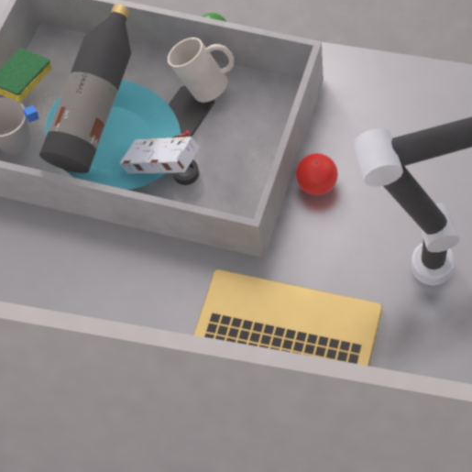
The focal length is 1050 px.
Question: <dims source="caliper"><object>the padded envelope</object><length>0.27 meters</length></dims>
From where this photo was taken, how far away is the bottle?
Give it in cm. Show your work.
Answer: Physical span ≈ 31.8 cm
Endpoints: (62, 168), (123, 6)
Span in pixels = sqrt((123 - 62)^2 + (168 - 6)^2) = 173 px
Distance from the camera = focal length * physical span / span in pixels = 1050 * 31.8 / 173 = 193.0 cm
